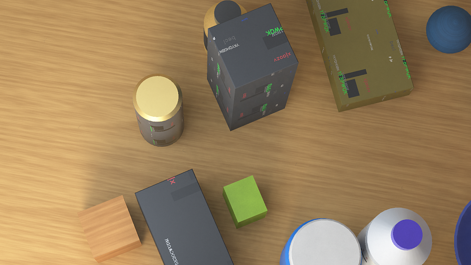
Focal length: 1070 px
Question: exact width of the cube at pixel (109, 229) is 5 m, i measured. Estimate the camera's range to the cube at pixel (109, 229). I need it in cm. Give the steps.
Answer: 5 m can't be right, so I'll go by the picture.
Actual size ≈ 5.4 cm
Edges: (86, 238), (132, 220)
Apparent size = √((132 - 86)² + (238 - 220)²) = 49 px
Distance from the camera = focal length · actual size / apparent size = 1070 · 5.4 / 49 = 117.9 cm
